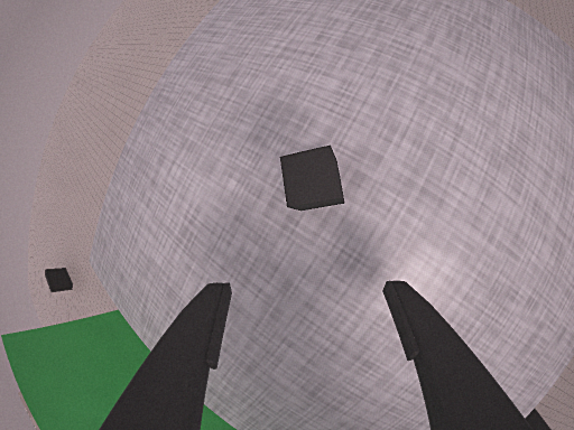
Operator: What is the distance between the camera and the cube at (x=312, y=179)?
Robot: 6.6 in
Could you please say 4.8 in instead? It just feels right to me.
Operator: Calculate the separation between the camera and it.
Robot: 6.6 in
